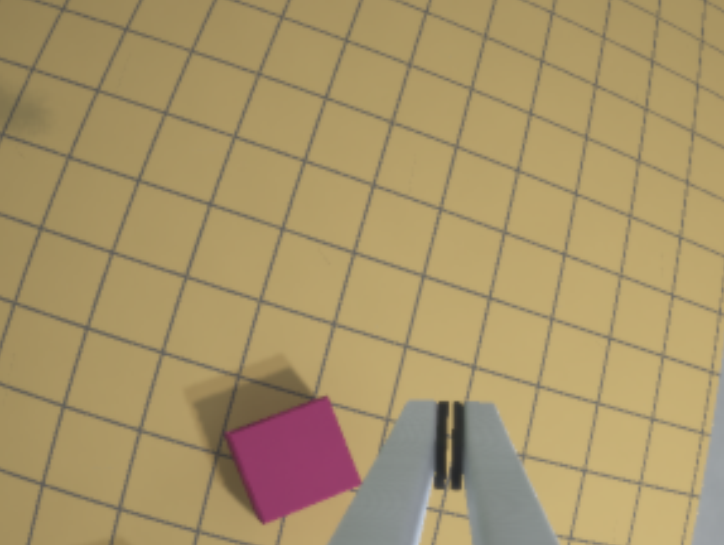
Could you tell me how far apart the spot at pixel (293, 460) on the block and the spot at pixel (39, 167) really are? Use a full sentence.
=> Measured point to point, the spot at pixel (293, 460) on the block and the spot at pixel (39, 167) are 20 cm apart.
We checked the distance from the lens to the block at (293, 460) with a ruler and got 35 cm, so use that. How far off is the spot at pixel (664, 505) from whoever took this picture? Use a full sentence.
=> The spot at pixel (664, 505) is at a depth of 42.3 cm.
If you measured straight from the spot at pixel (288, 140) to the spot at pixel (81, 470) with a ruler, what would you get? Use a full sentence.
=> As the crow flies, the spot at pixel (288, 140) to the spot at pixel (81, 470) is 20.3 cm.
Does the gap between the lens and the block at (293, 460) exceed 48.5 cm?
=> no
